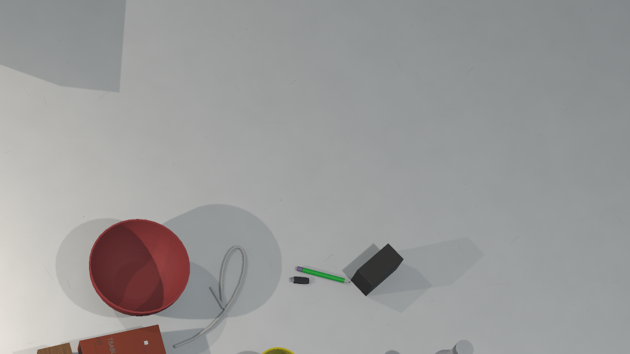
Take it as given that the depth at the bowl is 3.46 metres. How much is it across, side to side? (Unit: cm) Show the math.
Distance from the camera ~ 346.0 cm (from the question)
Opposite edges: (89, 267), (189, 267)
Span in pixels = 189 - 89 = 100 px
Focal length ~ 1500 px
Actual span = distance from the camera * span in pixels / focal length = 346.0 * 100 / 1500 = 23.1 cm
